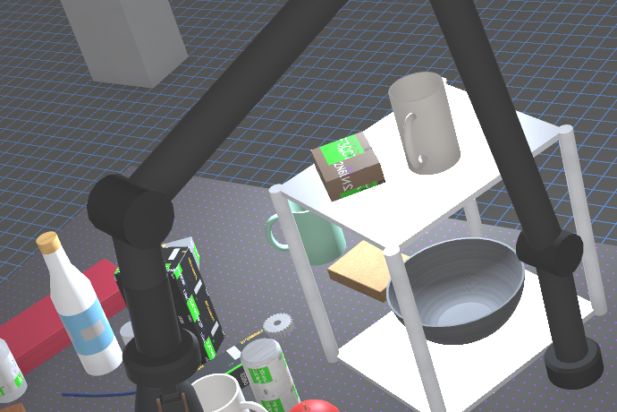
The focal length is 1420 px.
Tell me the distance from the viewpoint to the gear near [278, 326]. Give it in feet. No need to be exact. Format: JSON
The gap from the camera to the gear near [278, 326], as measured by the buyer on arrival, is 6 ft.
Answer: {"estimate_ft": 6}
